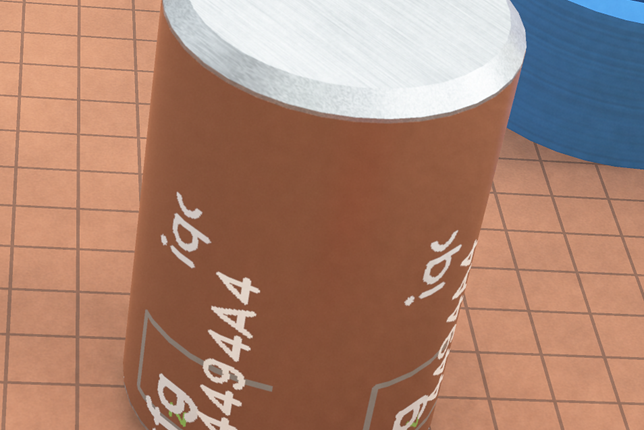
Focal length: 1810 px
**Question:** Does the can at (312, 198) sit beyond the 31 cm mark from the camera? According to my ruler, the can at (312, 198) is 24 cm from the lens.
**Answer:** nope

